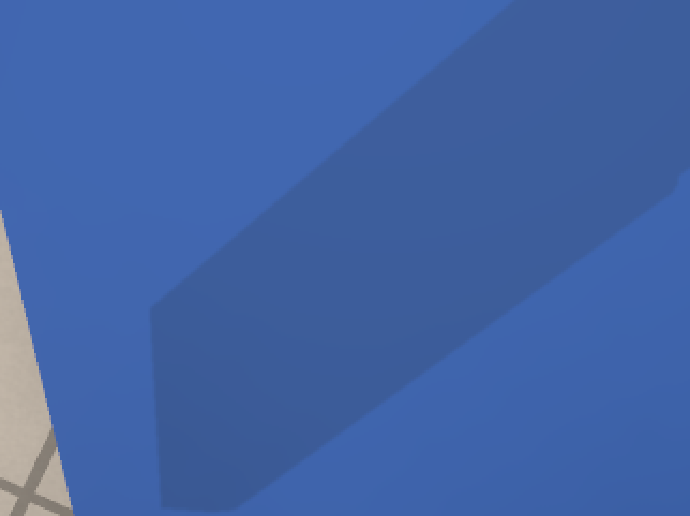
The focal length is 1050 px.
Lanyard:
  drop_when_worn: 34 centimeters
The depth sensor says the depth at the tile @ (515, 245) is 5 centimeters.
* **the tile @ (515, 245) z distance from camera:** 5 centimeters.
